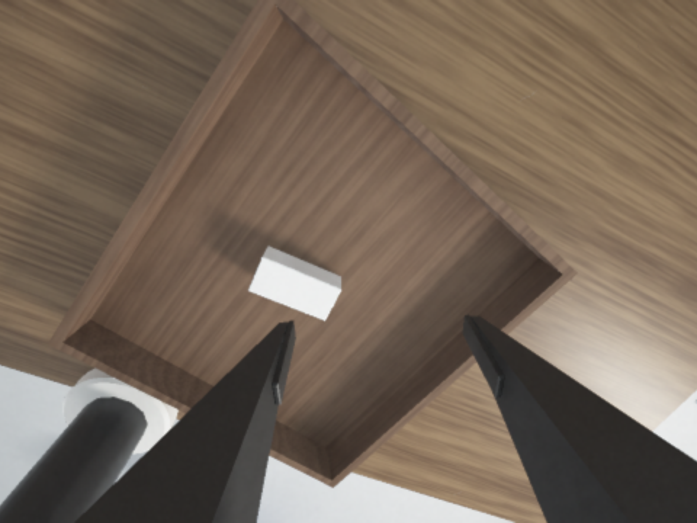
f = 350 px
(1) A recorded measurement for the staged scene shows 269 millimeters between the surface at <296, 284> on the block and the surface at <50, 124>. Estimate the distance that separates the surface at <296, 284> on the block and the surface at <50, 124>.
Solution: It comes to 269 millimeters.
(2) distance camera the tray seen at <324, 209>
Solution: 360 millimeters.
